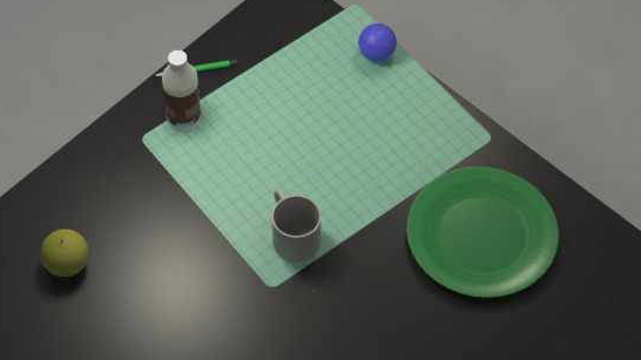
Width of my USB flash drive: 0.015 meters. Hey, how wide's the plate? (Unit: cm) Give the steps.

Distance from the camera ~ 287.4 cm
Edges: (408, 225), (558, 238)
Size in the image = sqrt((558 - 408)**2 + (238 - 225)**2) = 151 px
Focal length ~ 1780 px
Actual size = distance from the camera * size in the image / focal length = 287.4 * 151 / 1780 = 24.4 cm
